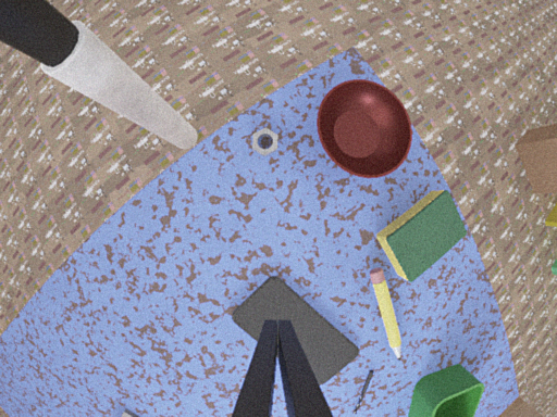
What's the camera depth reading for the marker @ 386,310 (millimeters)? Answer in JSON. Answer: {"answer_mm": 290}
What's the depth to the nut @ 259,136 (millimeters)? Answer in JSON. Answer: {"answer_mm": 279}
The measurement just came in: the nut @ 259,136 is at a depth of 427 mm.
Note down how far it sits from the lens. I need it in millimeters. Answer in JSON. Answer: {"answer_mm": 427}
